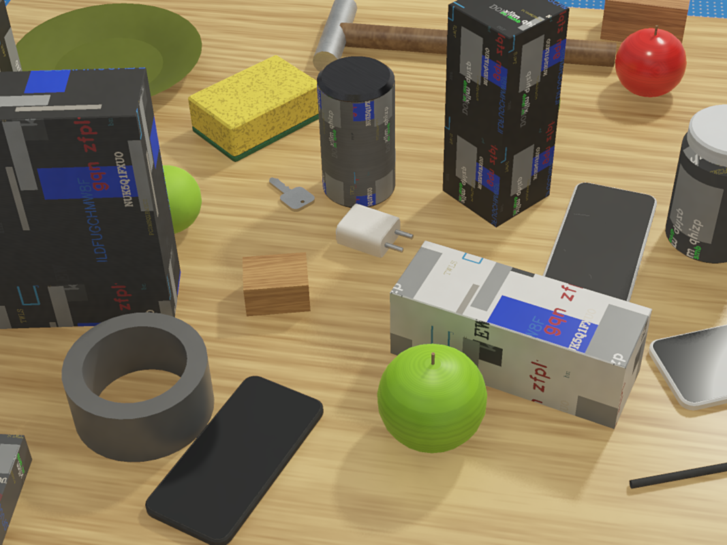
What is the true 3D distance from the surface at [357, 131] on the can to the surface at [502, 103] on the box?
~12.7 cm
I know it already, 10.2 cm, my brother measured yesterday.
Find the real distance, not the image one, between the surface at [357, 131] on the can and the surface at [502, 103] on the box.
10.2 cm, going by the figure you gave.
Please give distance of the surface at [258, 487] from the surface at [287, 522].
2.6 cm
